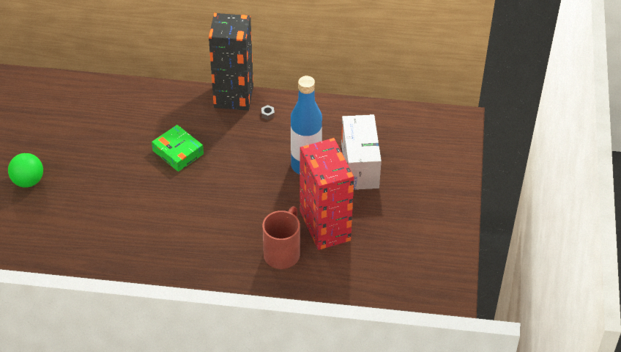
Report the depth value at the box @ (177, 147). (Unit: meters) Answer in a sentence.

Seen from the camera, the box @ (177, 147) lies at a depth of 2.46 m.

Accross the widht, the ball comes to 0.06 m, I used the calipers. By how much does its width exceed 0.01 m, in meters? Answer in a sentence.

That comes to 0.05 m.

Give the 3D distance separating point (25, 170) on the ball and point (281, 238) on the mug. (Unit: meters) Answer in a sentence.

The segment joining point (25, 170) on the ball and point (281, 238) on the mug has a length of 0.49 m.

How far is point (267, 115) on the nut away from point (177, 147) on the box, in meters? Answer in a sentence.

Point (267, 115) on the nut and point (177, 147) on the box are 0.19 m apart.

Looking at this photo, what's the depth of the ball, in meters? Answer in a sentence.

The camera sees the ball at a depth of 2.2 m.

